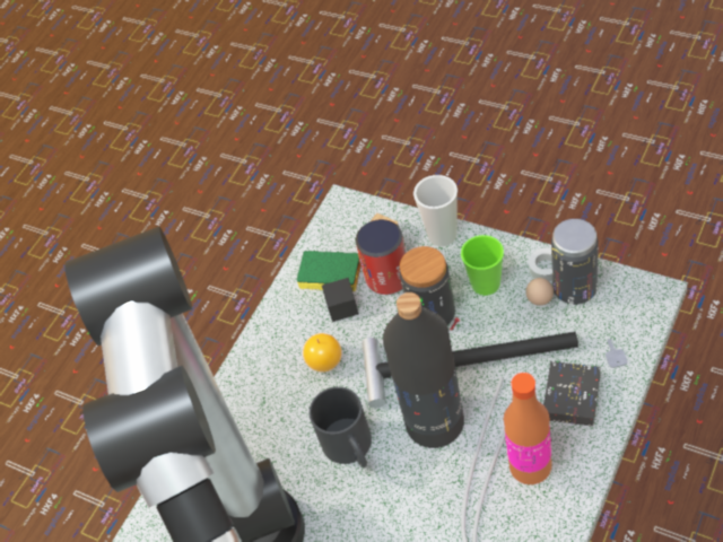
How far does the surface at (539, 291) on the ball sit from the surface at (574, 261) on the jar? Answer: 0.1 m
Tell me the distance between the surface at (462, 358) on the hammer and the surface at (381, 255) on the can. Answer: 0.2 m
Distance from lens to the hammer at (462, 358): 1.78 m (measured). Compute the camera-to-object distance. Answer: 1.78 m
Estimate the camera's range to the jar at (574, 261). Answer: 1.73 m
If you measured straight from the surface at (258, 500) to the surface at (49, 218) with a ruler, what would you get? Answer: 2.19 m
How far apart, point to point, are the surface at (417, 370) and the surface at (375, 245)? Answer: 0.34 m
